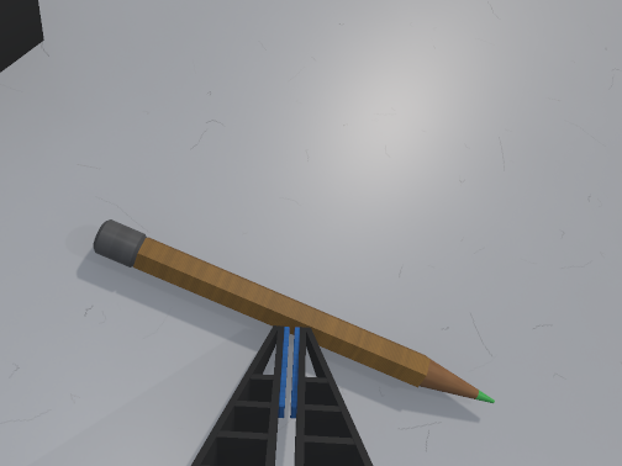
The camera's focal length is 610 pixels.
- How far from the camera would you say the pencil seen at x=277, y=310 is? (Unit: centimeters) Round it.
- roughly 16cm
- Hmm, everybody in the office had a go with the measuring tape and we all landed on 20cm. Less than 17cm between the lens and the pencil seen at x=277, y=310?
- no
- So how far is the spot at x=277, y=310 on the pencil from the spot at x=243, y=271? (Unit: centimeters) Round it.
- roughly 2cm
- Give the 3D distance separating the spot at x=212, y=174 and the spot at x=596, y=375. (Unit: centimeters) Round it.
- roughly 17cm
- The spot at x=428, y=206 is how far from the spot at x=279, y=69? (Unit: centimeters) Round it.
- roughly 9cm
